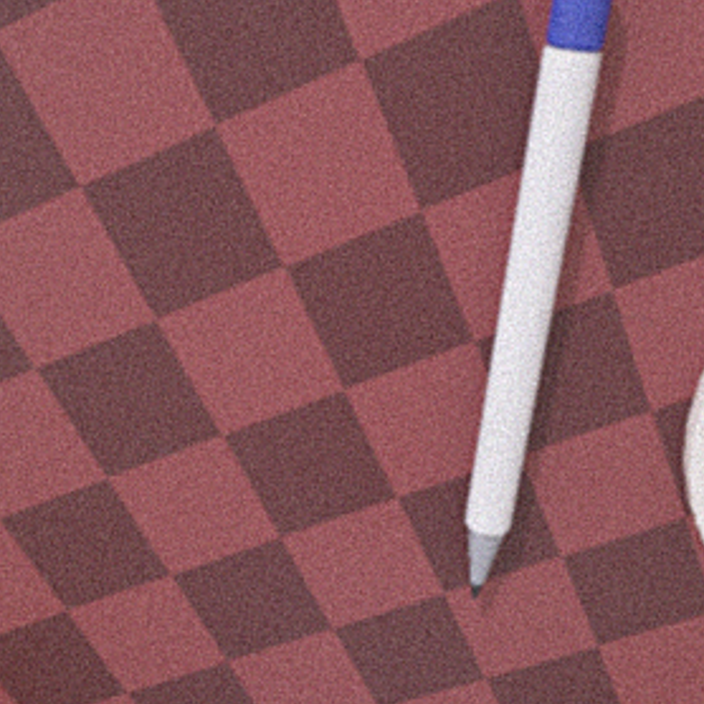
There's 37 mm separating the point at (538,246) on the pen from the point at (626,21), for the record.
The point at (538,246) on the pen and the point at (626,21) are 37 mm apart.
